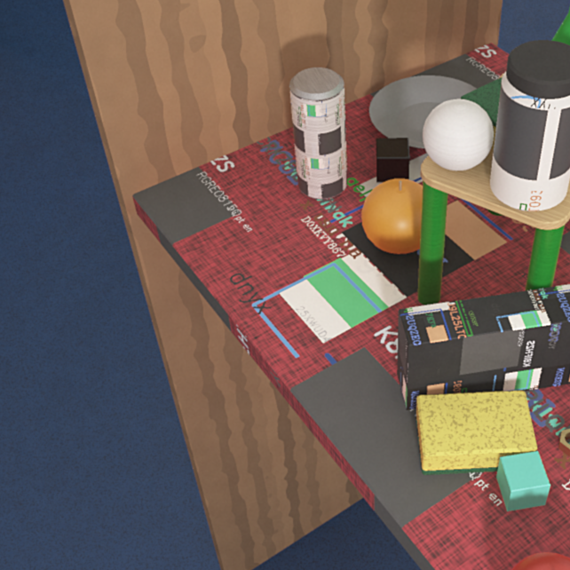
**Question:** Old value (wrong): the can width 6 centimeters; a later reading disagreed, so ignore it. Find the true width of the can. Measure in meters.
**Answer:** 0.05 meters

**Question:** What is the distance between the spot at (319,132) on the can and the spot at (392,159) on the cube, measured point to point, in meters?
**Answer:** 0.098 meters

